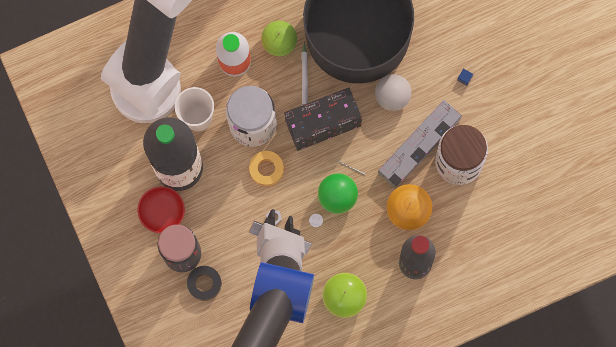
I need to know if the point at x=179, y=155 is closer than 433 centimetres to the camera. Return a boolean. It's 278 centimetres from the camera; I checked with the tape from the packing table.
true
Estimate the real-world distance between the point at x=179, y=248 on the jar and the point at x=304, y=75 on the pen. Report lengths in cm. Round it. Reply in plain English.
It comes to 34 centimetres.
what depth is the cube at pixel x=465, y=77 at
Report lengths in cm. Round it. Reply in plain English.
The camera is 298 centimetres from the cube at pixel x=465, y=77.
